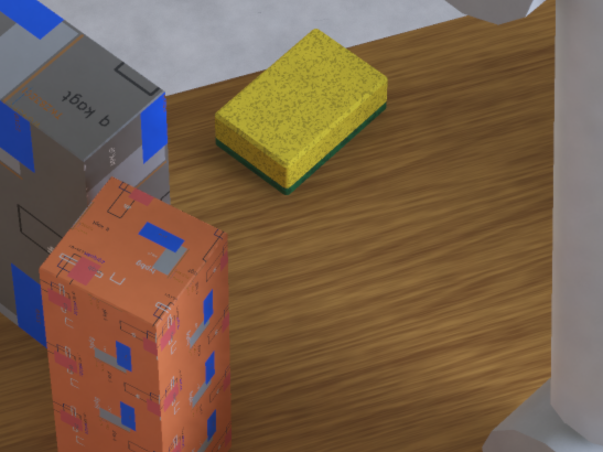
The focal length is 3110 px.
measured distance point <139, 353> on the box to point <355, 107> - 0.3 meters.
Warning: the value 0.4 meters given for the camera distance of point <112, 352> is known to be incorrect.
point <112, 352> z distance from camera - 1.5 meters.
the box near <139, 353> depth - 1.5 meters.
